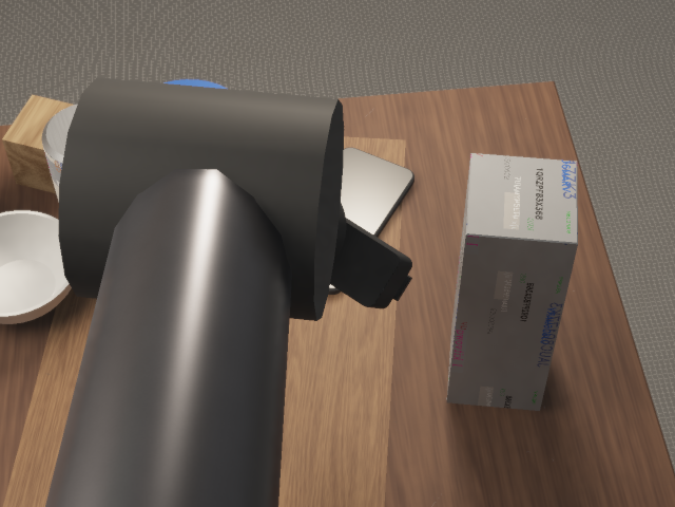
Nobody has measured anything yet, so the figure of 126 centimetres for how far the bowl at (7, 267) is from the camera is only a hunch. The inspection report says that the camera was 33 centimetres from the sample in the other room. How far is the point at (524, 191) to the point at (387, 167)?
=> ~29 centimetres
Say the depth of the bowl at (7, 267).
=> ~101 centimetres
